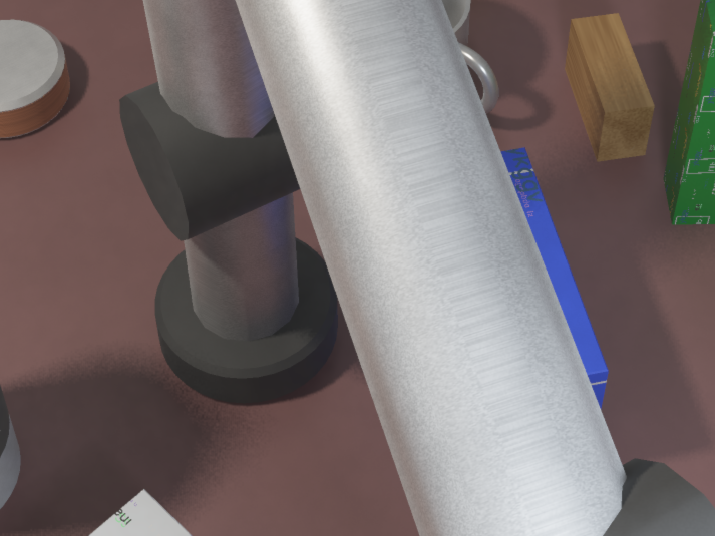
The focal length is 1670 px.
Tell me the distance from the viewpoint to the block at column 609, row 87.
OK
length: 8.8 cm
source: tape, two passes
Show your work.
Actual span = 8.8 cm (your figure)
Opposite edges: (585, 17), (633, 156)
Span in pixels = √((633 − 585)² + (156 − 17)²) = 147 px
Distance = focal length × actual span / span in pixels = 1670 × 8.8 / 147 = 100.0 cm
